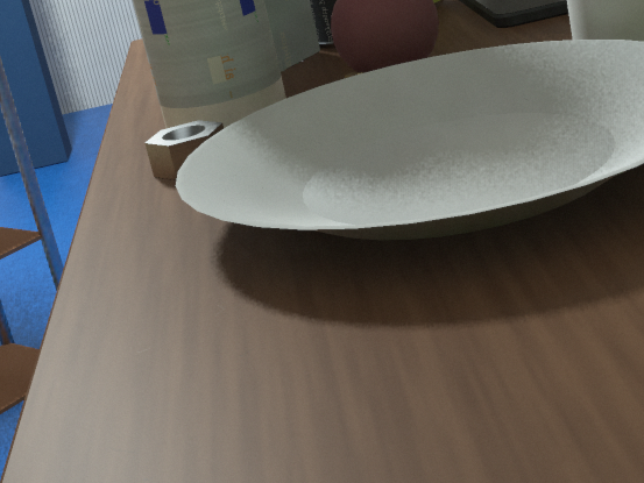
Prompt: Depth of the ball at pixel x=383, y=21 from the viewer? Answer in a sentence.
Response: The depth is 63.6 cm.

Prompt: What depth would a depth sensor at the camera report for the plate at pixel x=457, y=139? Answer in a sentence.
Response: The depth is 53.6 cm.

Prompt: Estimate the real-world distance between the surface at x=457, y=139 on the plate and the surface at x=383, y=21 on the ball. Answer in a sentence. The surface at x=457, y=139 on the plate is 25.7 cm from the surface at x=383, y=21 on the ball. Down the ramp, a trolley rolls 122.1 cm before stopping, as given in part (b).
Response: It's 25.7 cm, as stated.

